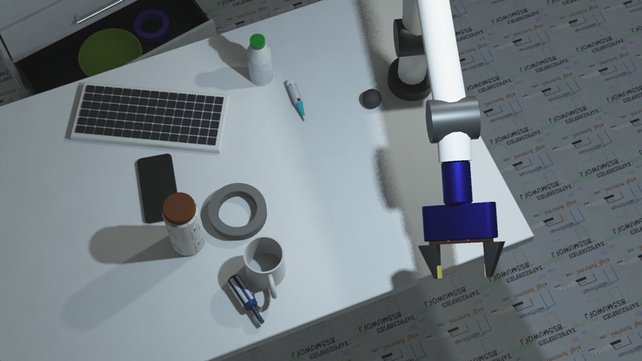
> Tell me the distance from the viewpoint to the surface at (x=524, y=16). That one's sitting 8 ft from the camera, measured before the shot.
It's 8 ft, as stated.
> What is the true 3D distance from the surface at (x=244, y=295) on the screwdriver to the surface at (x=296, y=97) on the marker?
Straight line: 1.1 ft.
